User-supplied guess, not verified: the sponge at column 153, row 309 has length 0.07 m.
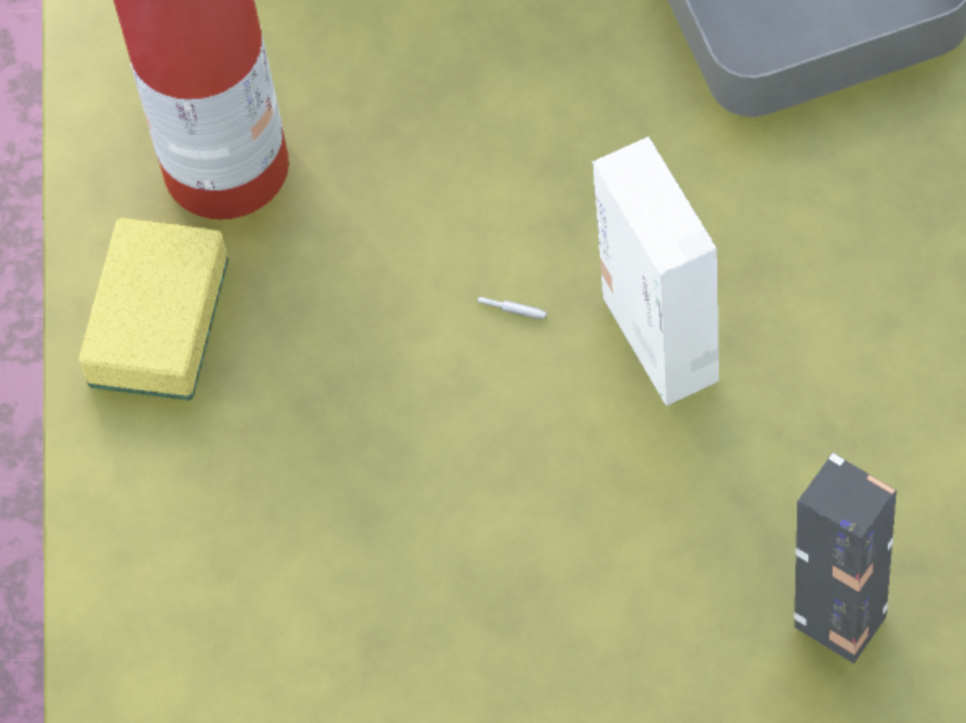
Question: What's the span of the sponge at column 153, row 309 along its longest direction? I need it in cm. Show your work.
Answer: Distance from the camera ≈ 230.3 cm
Edges: (132, 391), (175, 224)
Apparent size = sqrt((175 - 132)^2 + (391 - 224)^2) = 172 px
Focal length ≈ 3440 px
Actual size = distance from the camera * apparent size / focal length = 230.3 * 172 / 3440 = 11.5 cm
